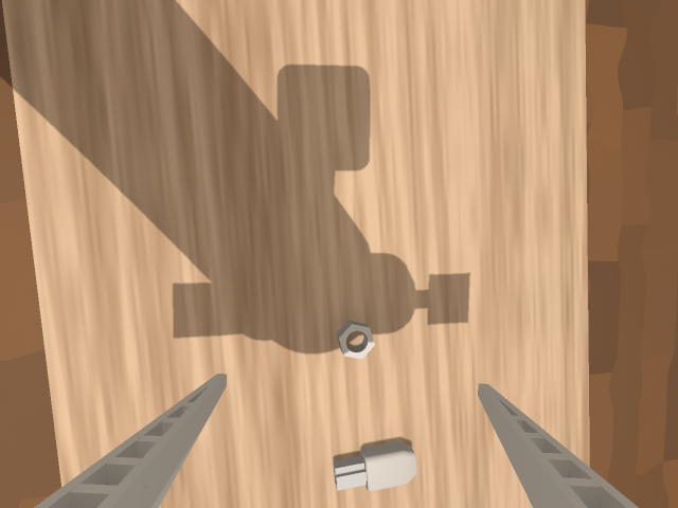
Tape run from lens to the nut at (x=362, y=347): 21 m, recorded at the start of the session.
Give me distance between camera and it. Roughly 21.2 centimeters. The 21 m figure must have the wrong number or unit.
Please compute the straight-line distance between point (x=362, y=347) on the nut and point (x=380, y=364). 1.6 centimeters
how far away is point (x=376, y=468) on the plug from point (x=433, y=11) 22.7 centimeters
